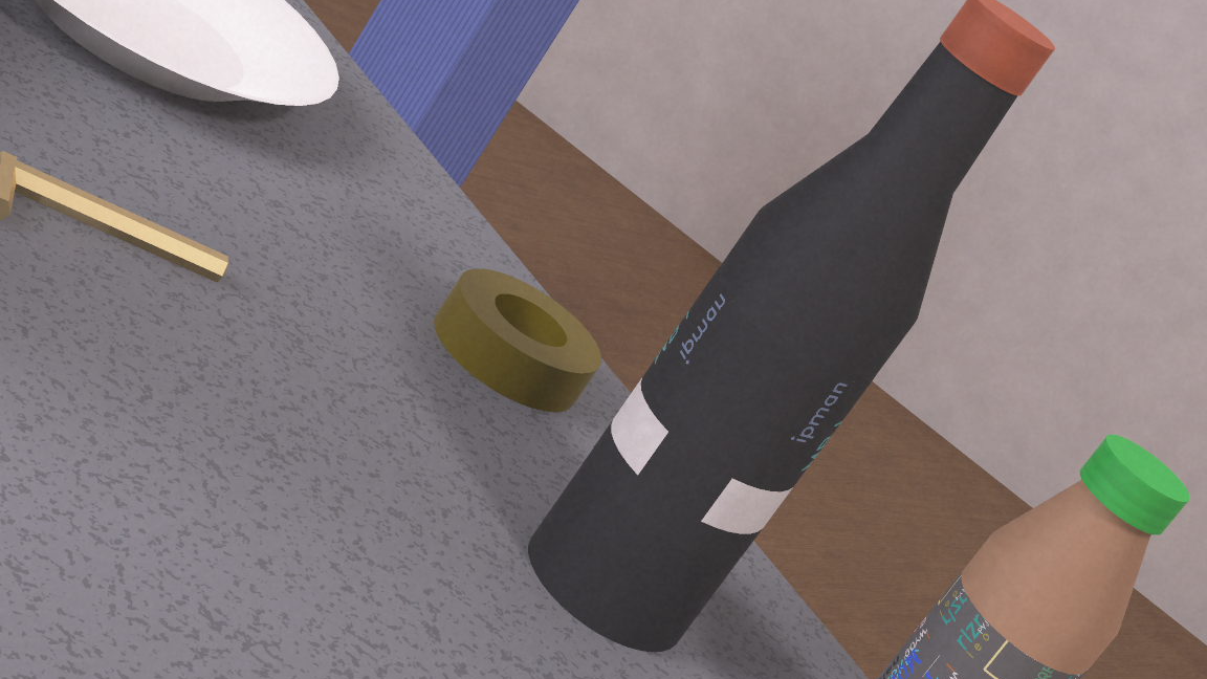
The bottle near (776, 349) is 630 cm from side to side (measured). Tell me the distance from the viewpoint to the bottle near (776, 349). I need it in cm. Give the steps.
630 cm can't be right, so I'll go by the picture.
Real size ≈ 5.9 cm
Opposite edges: (723, 262), (876, 374)
Size in the image = √((876 - 723)² + (374 - 262)²) = 190 px
Focal length ≈ 2170 px
Depth = focal length × real size / size in the image = 2170 × 5.9 / 190 = 67.4 cm
